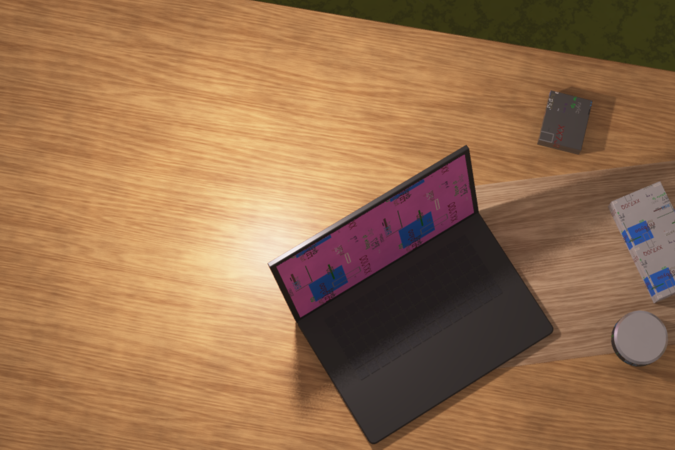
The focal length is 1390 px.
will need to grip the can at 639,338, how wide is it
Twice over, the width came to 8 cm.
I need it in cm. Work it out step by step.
Physical size = 8.0 cm (your figure)
Answer: 8.0 cm
